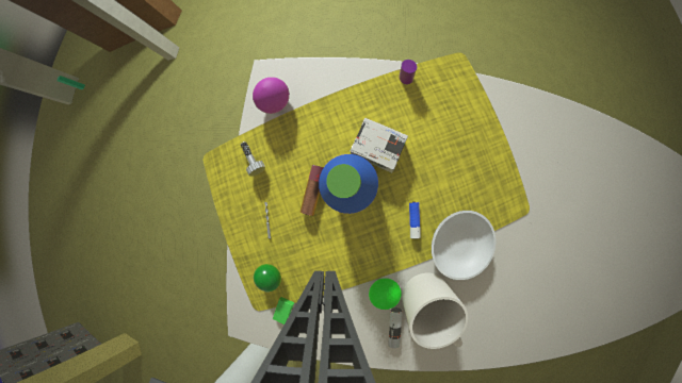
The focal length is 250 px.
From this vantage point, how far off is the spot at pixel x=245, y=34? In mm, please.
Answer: 1080 millimeters.
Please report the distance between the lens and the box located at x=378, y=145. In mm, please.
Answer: 327 millimeters.
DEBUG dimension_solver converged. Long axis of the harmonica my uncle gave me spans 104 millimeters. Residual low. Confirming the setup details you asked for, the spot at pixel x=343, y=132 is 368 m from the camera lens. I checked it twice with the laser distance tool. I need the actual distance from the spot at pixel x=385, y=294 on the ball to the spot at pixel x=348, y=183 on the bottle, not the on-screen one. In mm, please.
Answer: 174 millimeters.
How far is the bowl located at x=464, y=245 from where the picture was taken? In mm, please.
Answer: 337 millimeters.
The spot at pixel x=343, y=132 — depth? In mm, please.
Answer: That 368 m doesn't fit this picture. I'd estimate 368 millimeters.
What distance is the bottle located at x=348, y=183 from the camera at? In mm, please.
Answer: 222 millimeters.
